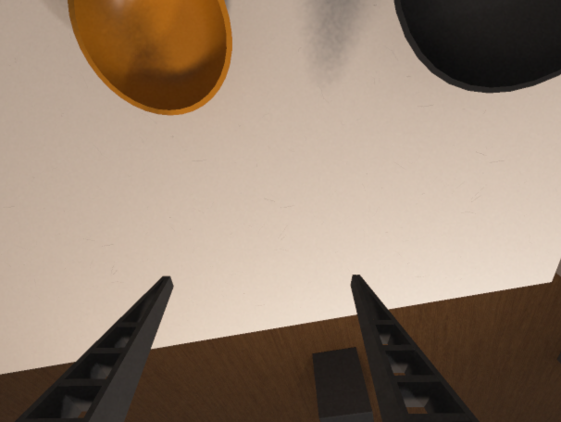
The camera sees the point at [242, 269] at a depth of 26.4 centimetres.
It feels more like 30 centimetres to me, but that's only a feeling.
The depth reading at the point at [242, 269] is 26.4 centimetres.
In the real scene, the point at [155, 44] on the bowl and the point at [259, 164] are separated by 9.8 centimetres, point to point.
